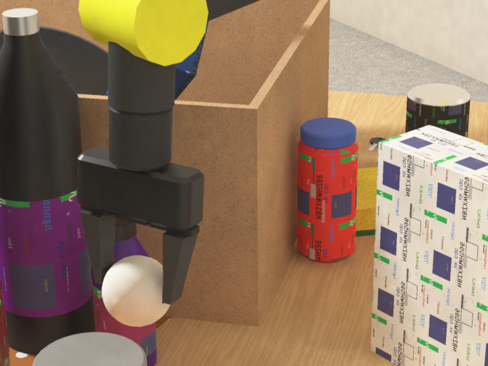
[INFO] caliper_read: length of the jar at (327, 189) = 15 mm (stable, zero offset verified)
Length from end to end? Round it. About 15 centimeters, going by the photo. Is 15 mm a typo?
